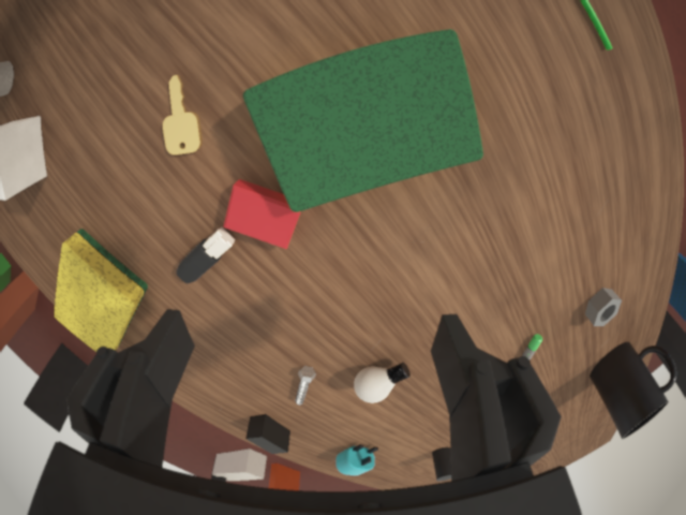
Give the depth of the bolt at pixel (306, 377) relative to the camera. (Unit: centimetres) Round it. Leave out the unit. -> 22
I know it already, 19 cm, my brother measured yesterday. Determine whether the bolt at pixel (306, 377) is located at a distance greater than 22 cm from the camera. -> No
